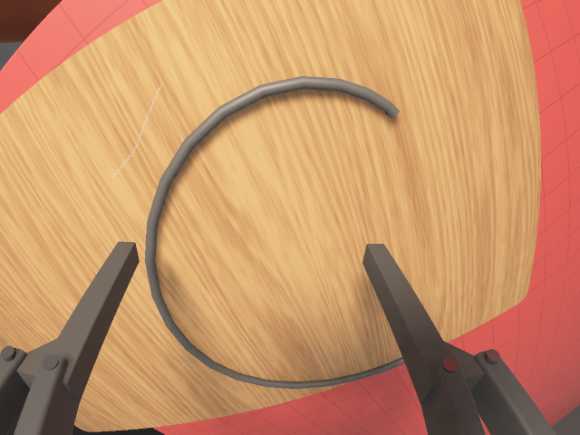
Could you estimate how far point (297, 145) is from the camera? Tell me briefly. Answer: The depth of point (297, 145) is 0.132 m.
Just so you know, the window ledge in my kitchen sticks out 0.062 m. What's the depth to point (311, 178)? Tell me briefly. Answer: The range from the camera to point (311, 178) is 0.14 m.
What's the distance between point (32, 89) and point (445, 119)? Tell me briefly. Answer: Between point (32, 89) and point (445, 119), the distance is 0.184 m.
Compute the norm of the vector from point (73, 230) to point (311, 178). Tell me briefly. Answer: The straight-line distance between point (73, 230) and point (311, 178) is 0.116 m.
